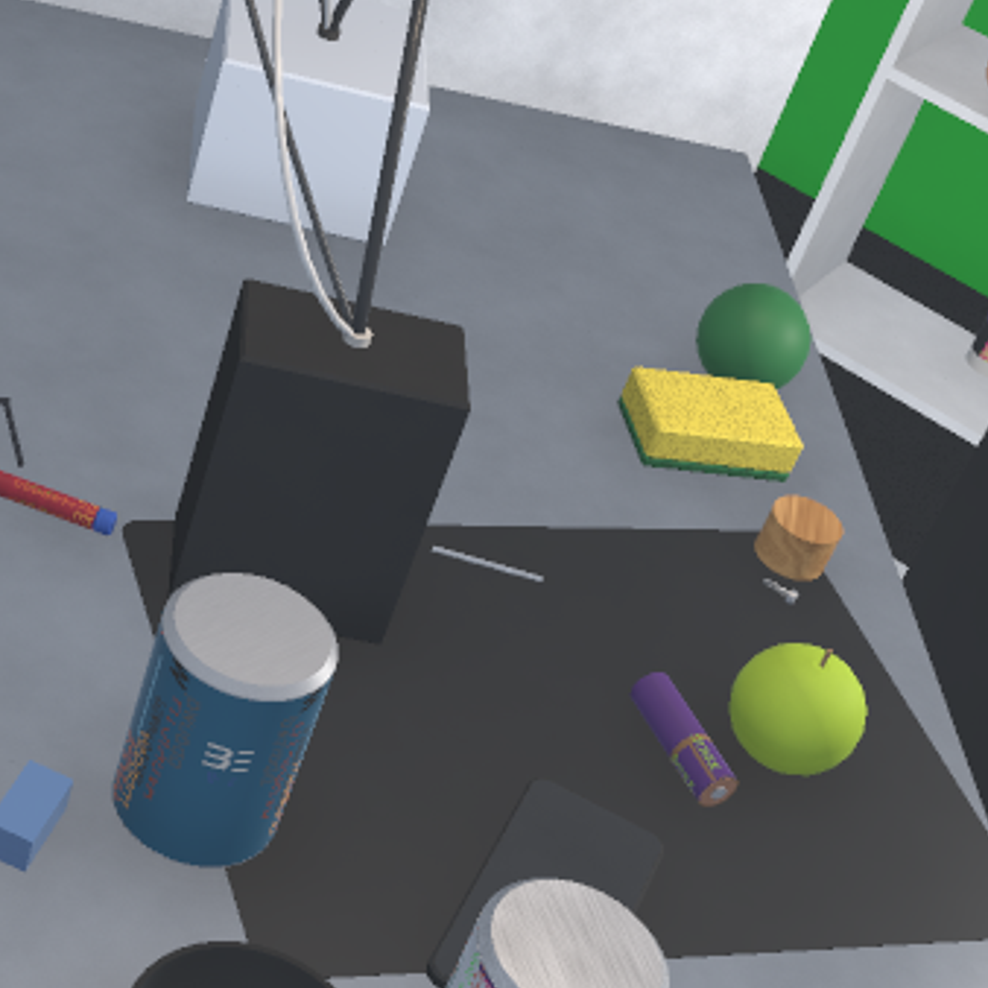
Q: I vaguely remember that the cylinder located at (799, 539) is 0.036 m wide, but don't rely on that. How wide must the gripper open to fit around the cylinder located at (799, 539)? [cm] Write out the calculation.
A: Depth: about 121.2 cm
Edge pixels: (765, 521), (831, 554)
Apparent size = sqrt((831 - 765)^2 + (554 - 521)^2) = 74 px
Focal length: about 2250 px
True size = depth * apparent size / focal length = 121.2 * 74 / 2250 = 4.0 cm
